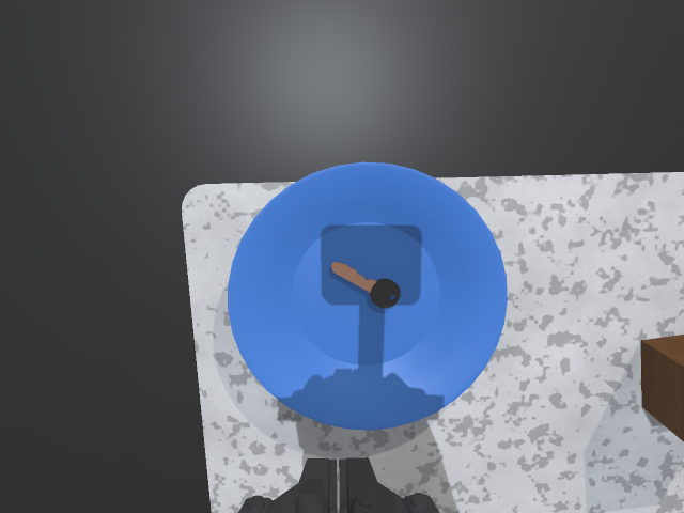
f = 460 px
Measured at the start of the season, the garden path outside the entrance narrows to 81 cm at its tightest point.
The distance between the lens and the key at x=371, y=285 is 30 cm.
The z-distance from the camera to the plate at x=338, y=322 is 30 cm.
